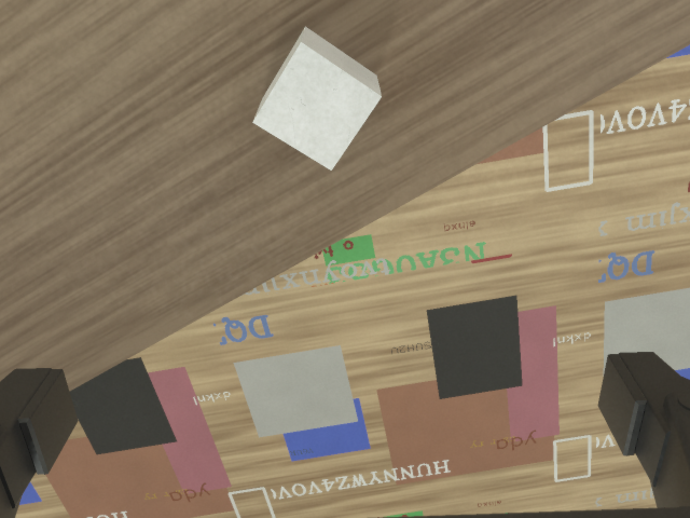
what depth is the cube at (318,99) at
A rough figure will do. Around 22 centimetres.
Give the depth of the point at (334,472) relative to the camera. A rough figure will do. Around 35 centimetres.
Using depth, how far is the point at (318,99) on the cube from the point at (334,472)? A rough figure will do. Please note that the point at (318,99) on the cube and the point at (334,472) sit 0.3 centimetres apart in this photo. I think there's been a mix-up: it looks like 22 centimetres, not 0.3 centimetres.
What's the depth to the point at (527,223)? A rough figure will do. Around 28 centimetres.
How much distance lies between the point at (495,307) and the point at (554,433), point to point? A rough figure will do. Around 9 centimetres.
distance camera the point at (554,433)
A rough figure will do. Around 34 centimetres.
